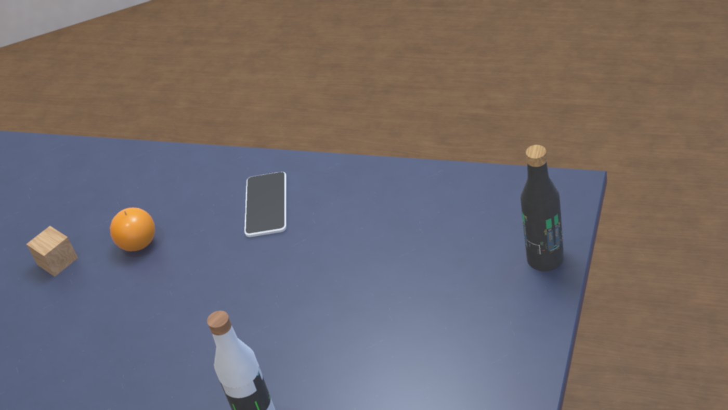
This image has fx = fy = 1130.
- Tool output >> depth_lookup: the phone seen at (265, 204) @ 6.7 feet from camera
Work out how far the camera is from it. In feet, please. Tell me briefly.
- Using the given value, 6.7 feet.
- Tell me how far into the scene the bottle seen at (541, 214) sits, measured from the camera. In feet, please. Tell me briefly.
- 5.7 feet.
